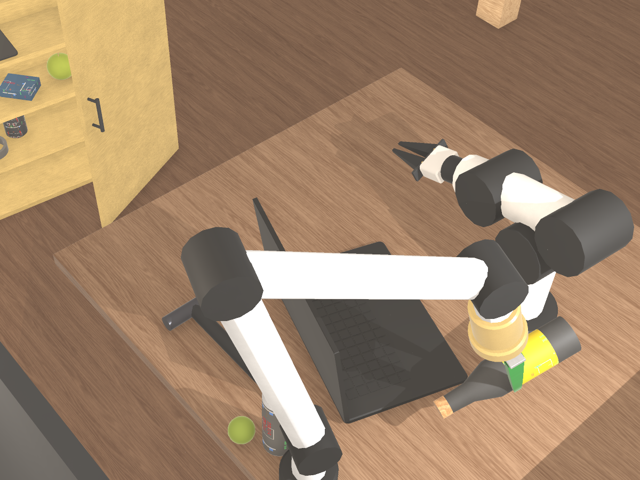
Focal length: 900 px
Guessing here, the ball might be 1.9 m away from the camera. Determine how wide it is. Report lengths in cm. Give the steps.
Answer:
Distance from the camera ≈ 137.9 cm
Edges: (228, 430), (255, 430)
Apparent span = 255 - 228 = 27 px
Real span = distance from the camera × apparent span / focal length = 137.9 × 27 / 900 = 4.1 cm
